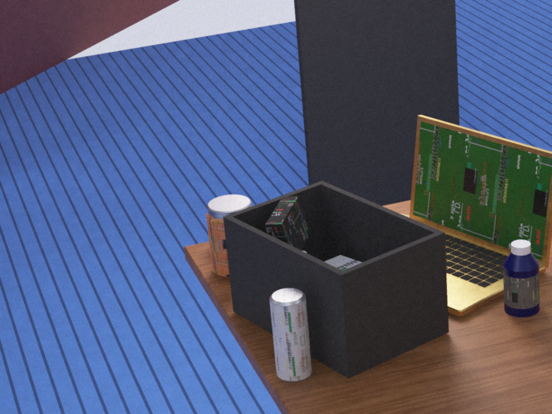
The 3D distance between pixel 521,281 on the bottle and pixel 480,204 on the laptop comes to 0.9 ft.
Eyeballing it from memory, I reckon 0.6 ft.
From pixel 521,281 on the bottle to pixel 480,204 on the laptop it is 0.9 ft.
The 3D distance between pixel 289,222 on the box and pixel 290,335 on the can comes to 0.8 ft.
